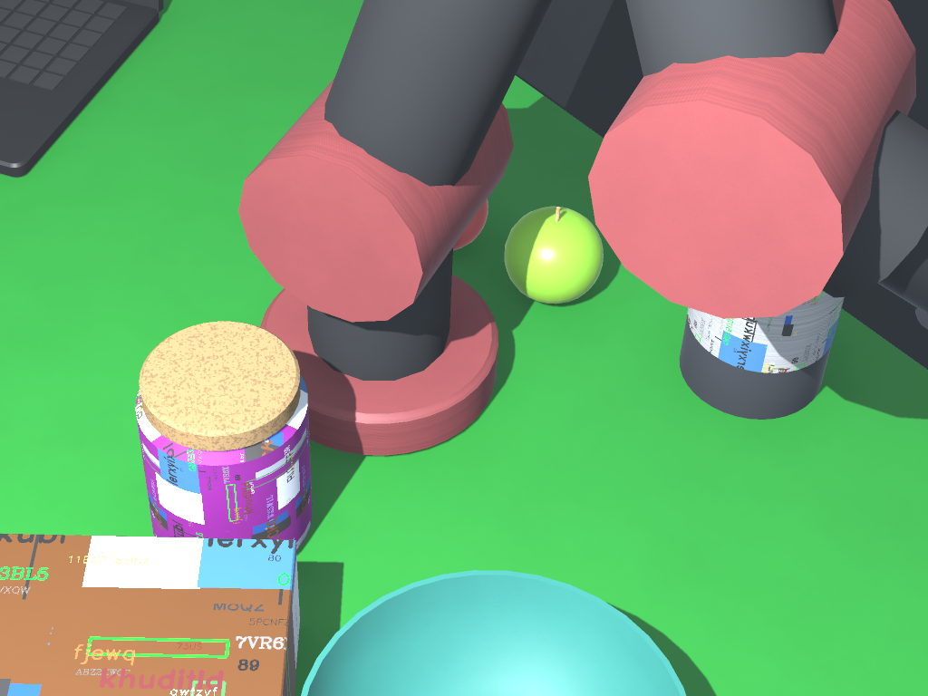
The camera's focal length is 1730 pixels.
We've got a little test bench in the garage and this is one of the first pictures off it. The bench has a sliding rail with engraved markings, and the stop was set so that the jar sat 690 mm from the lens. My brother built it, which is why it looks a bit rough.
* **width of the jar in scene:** 69 mm
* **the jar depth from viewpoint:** 690 mm
